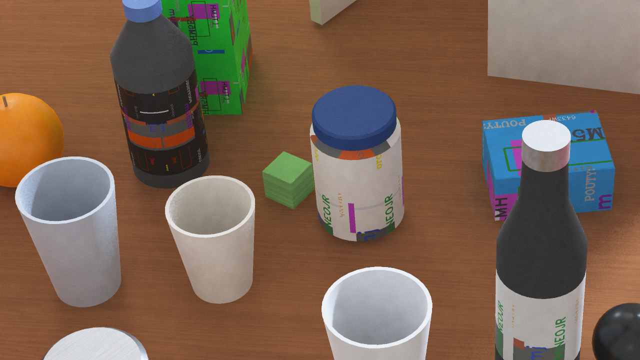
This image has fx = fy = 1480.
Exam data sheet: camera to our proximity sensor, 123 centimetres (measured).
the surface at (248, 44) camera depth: 136 centimetres
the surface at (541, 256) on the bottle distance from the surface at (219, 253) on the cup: 26 centimetres
